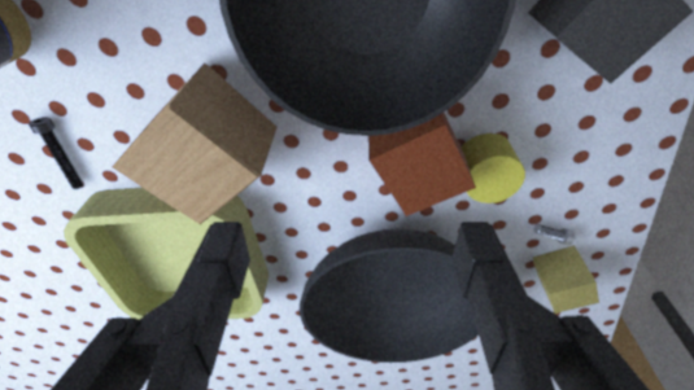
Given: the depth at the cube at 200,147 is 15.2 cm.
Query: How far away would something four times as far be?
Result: Going by the figure you gave, it's 60.8 cm.
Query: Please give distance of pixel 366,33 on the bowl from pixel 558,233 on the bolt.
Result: Straight line: 16.2 cm.
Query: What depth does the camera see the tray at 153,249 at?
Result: That's 25.1 cm.
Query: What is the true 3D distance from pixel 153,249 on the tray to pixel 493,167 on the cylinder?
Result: Straight line: 20.9 cm.
